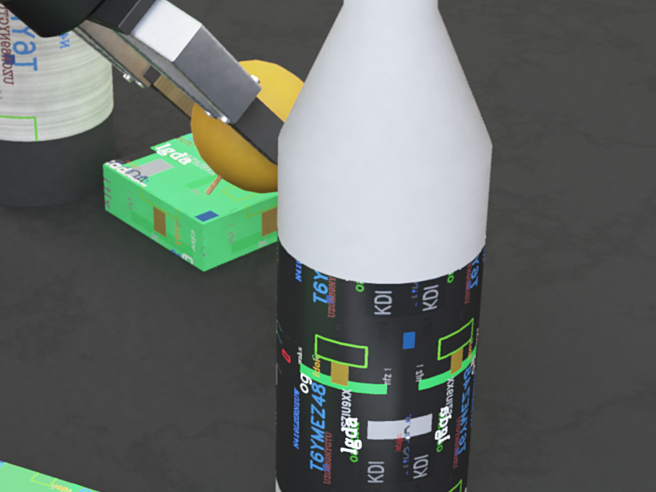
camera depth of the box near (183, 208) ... 89.9cm
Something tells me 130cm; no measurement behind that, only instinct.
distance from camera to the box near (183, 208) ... 89.9cm
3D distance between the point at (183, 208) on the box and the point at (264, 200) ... 4.3cm
